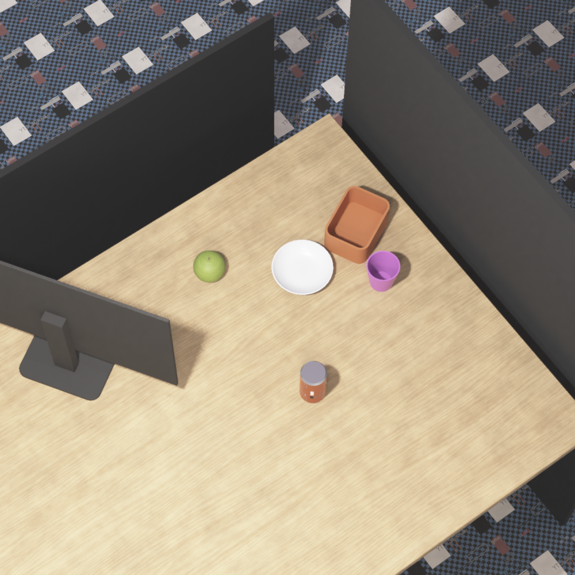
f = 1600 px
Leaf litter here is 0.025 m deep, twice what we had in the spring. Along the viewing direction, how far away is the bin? 4.21 m
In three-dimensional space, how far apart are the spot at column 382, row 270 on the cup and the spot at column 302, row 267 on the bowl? 0.21 m
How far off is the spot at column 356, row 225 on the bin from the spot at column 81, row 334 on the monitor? 0.82 m
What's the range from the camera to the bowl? 4.15 m
